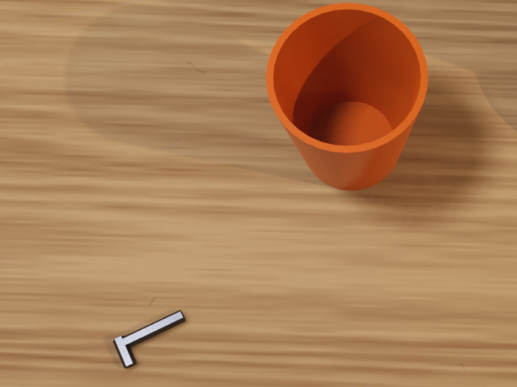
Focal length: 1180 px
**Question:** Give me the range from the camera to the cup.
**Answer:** I'd say 56.7 cm.

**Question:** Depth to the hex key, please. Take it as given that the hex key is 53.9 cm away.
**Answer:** The camera is 53.9 cm from the hex key.

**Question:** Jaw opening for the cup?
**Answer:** 6.6 cm wide.

